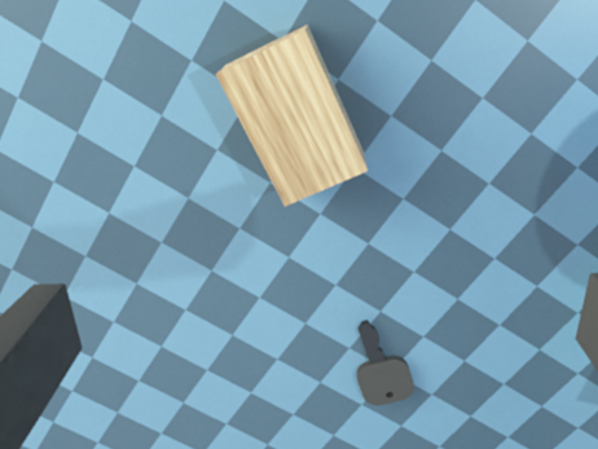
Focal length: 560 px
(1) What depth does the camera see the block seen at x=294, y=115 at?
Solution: Around 20.8 cm
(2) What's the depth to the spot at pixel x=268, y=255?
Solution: Around 25.9 cm
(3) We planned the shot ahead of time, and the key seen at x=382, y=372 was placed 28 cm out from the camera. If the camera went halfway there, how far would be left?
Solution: 14 cm
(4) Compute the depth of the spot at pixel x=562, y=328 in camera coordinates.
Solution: Around 26.9 cm
